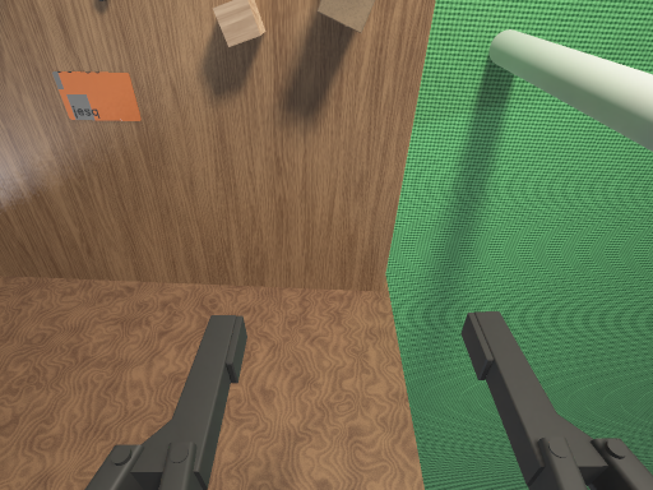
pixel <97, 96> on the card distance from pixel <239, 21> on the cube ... 20.1 cm
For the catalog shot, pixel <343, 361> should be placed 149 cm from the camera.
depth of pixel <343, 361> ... 50 cm
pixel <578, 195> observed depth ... 133.7 cm
